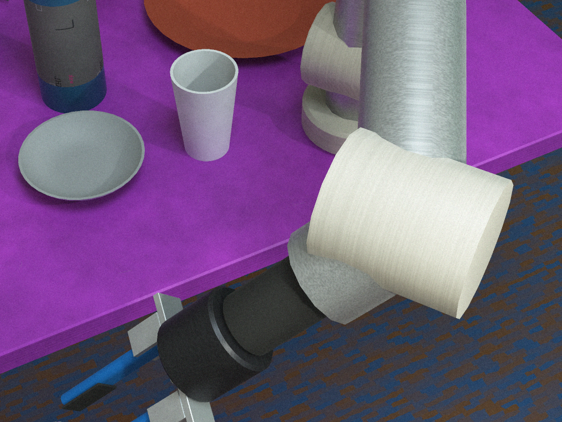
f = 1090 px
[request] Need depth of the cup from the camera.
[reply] 111.1 centimeters
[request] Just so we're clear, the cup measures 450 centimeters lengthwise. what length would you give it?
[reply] Roughly 11.8 centimeters. The 450 centimeters figure must have the wrong number or unit.
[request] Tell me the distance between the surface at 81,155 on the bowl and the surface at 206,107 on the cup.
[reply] 16.2 centimeters
